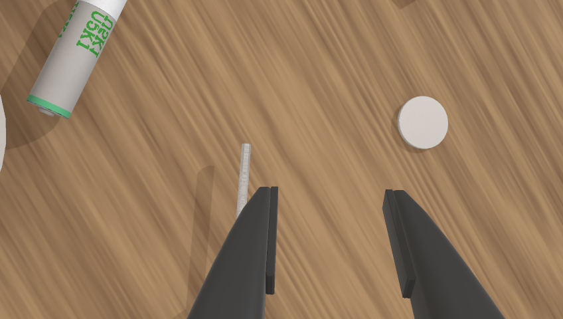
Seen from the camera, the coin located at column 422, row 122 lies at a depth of 7.7 in.
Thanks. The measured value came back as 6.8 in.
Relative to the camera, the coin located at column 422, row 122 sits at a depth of 6.8 in.
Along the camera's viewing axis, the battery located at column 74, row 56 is 5.6 in out.
